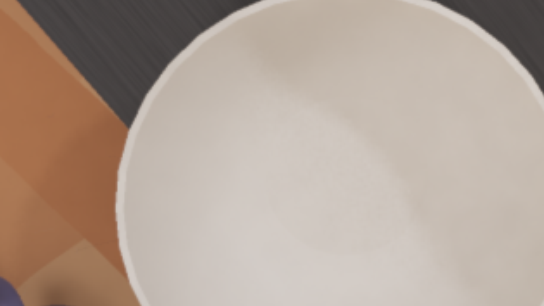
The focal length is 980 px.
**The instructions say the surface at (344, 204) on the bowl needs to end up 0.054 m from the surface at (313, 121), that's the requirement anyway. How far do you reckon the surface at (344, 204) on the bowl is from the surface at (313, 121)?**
0.041 m

